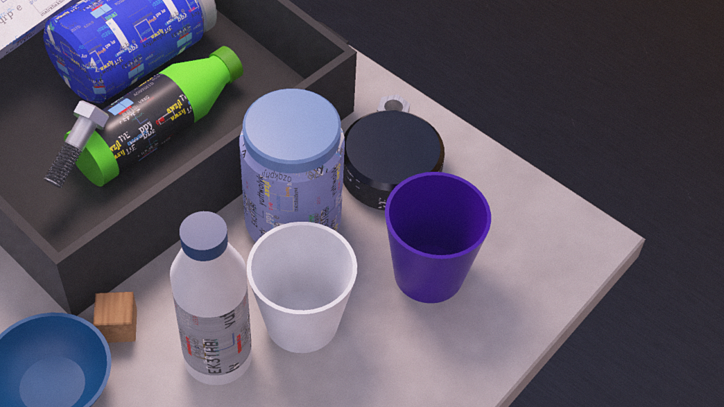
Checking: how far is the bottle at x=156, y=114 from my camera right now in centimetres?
96.1 cm
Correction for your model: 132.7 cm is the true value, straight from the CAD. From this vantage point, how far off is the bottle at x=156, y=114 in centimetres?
132.7 cm
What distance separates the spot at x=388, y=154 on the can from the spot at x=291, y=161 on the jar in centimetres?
19 cm
